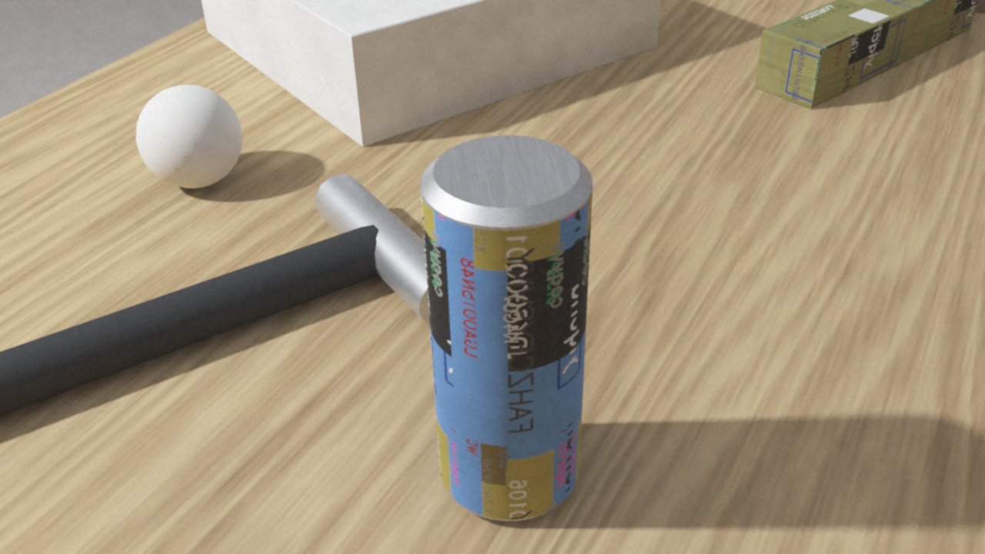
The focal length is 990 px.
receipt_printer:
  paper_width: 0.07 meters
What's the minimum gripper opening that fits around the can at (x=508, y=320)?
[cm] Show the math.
Distance ~ 32.3 cm
Endpoints: (430, 328), (585, 328)
Size in the image = 585 - 430 = 155 px
Physical size = distance * size in the image / focal length = 32.3 * 155 / 990 = 5.1 cm
